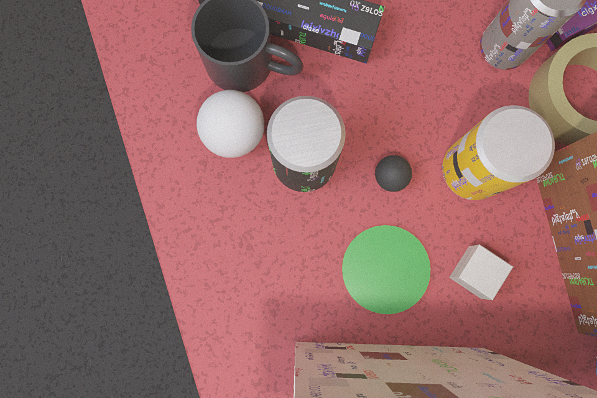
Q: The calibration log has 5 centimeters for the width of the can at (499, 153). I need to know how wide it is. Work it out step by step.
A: Actual size ≈ 5.0 cm (as stated)
No estimate is needed, so the answer is 5.0 cm.
